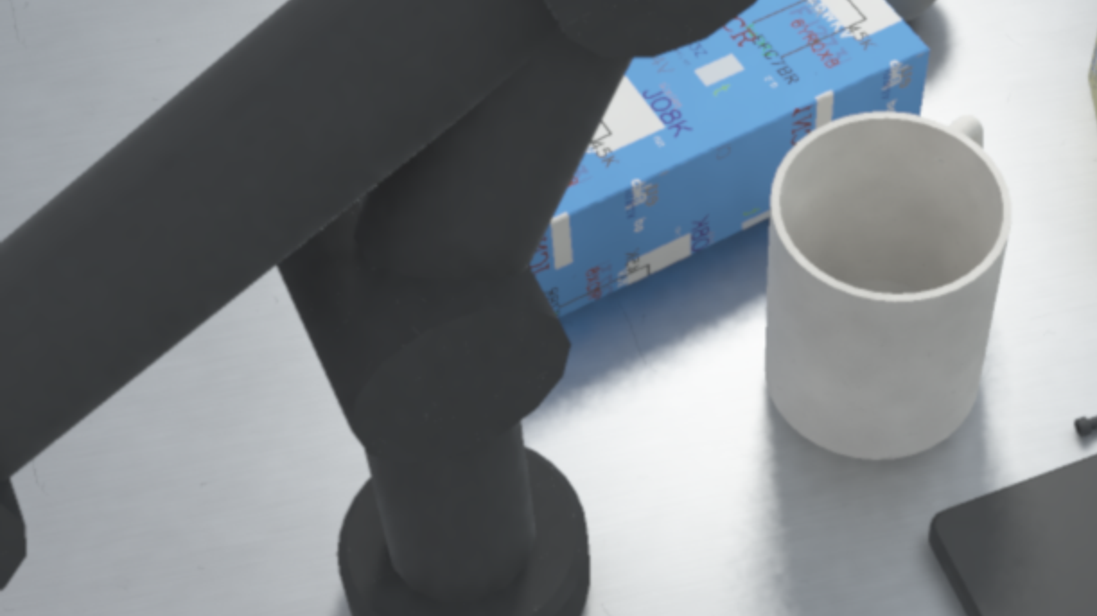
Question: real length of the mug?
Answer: Around 5.4 in long.

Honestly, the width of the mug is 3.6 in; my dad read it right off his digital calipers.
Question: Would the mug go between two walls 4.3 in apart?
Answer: Yes.

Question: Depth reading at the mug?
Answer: 34.9 in from the camera.

